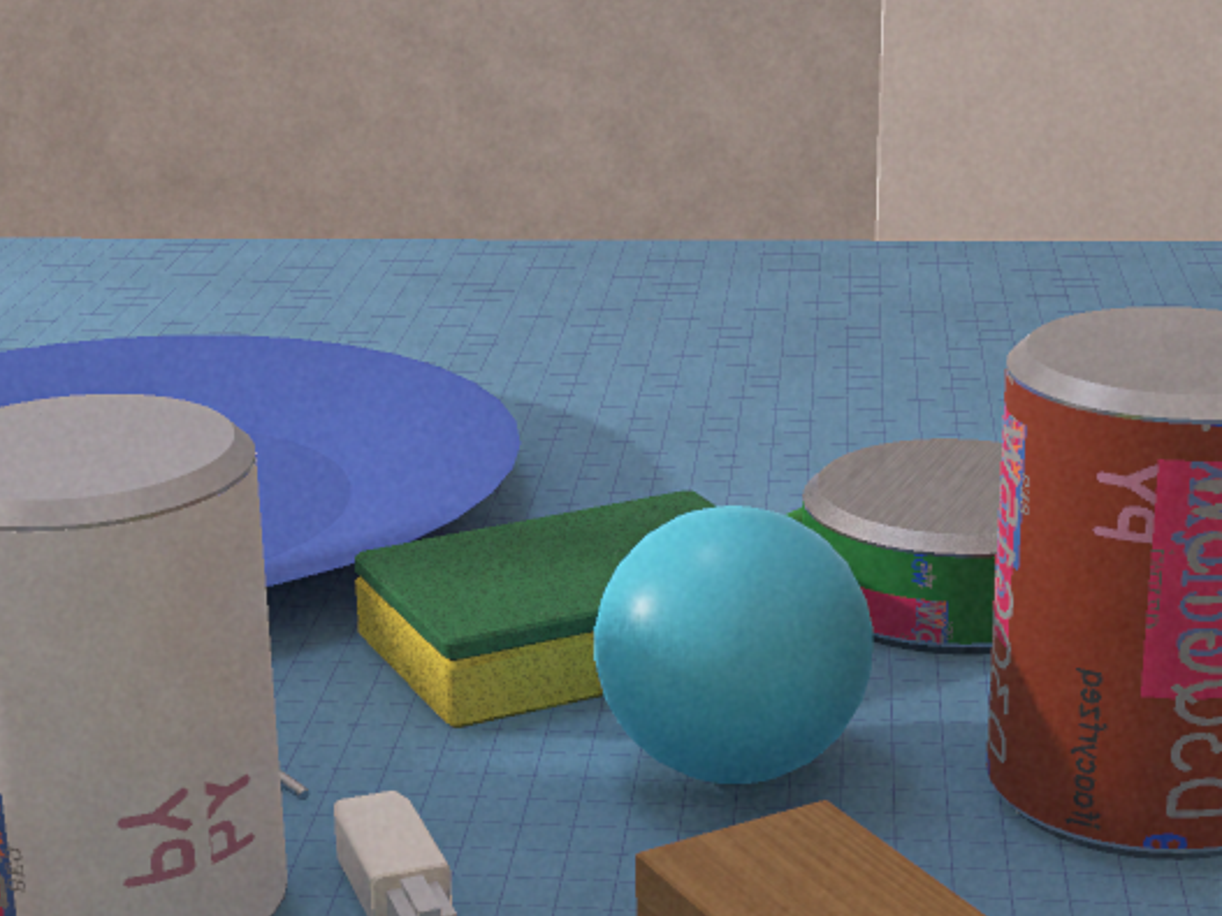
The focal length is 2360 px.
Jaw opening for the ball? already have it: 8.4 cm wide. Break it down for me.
Actual size = 8.4 cm (given)
Answer: 8.4 cm
